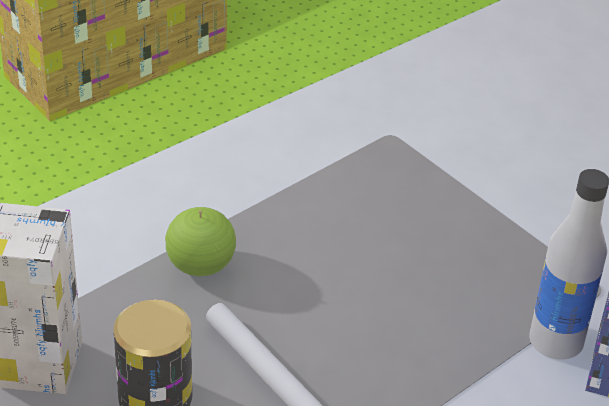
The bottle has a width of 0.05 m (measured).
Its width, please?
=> The true width of the bottle is 0.05 m.
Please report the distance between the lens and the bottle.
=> Measured from the camera, the bottle is 1.2 m away.
